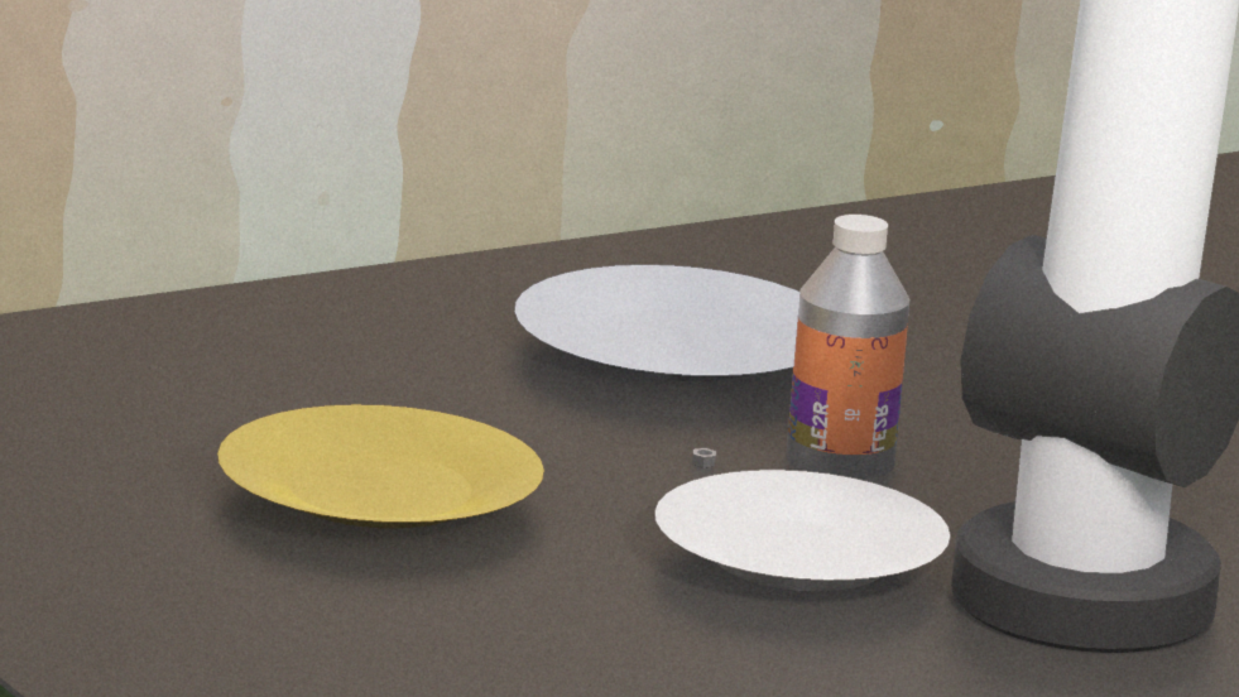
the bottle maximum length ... 0.15m
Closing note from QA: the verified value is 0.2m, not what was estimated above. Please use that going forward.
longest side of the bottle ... 0.2m
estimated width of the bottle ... 0.08m
